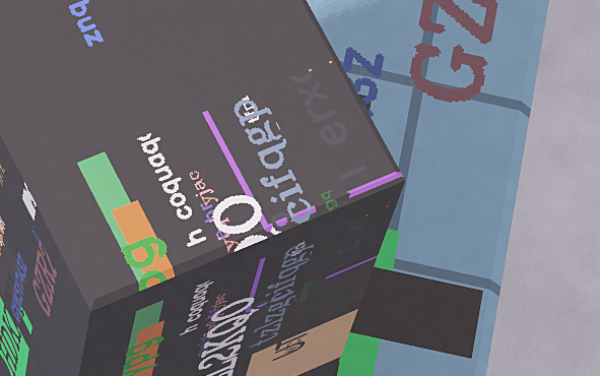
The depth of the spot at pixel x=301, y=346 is 16 inches.
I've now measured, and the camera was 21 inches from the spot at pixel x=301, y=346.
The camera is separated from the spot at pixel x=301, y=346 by 21 inches.
